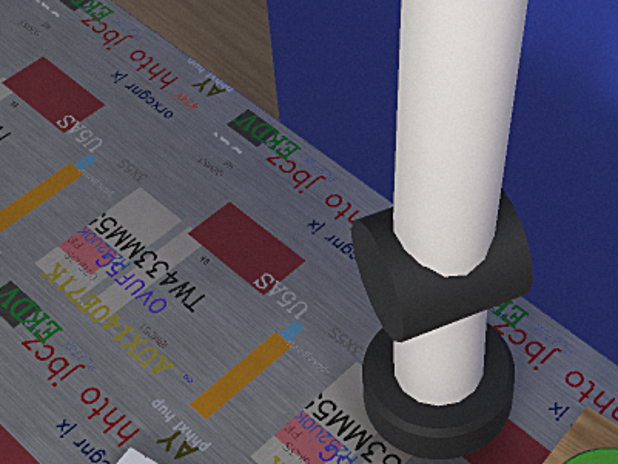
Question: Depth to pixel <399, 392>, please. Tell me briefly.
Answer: Along the camera's viewing axis, pixel <399, 392> is 87cm out.

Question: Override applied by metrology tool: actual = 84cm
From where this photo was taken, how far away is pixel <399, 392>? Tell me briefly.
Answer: In camera coordinates, pixel <399, 392> has a depth of 84cm.

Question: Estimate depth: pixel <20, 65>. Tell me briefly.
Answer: The scene depth at pixel <20, 65> is 108.4cm.

